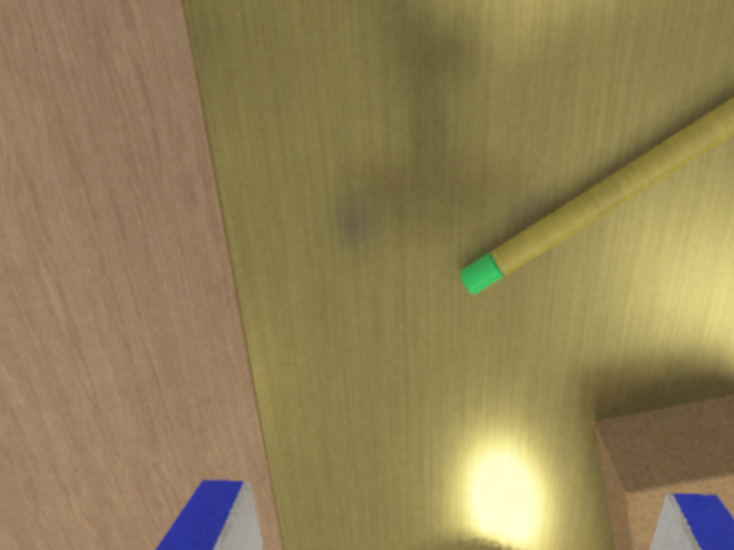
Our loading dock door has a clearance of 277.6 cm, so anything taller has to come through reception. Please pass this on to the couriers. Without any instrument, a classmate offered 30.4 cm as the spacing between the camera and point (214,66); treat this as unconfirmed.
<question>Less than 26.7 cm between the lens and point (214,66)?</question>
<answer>Yes.</answer>
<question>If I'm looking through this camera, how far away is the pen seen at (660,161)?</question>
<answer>17.5 cm.</answer>
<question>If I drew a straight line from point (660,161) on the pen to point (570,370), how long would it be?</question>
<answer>9.3 cm.</answer>
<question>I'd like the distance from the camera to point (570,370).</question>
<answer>22 cm.</answer>
